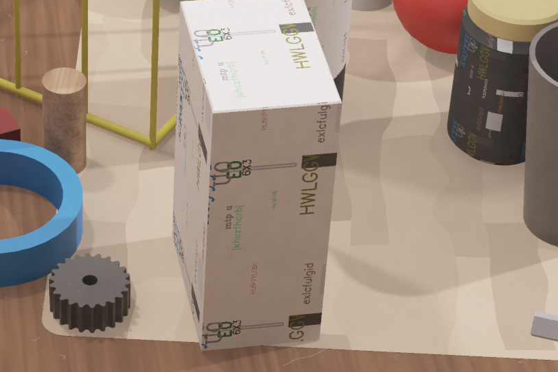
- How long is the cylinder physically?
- approximately 0.053 m
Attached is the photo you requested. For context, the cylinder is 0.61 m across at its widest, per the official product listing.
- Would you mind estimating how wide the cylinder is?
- 0.61 m can't be right. It looks like about 0.024 m.
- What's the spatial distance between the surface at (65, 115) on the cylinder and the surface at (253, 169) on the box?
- approximately 0.185 m
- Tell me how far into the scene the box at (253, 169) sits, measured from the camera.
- approximately 1.054 m
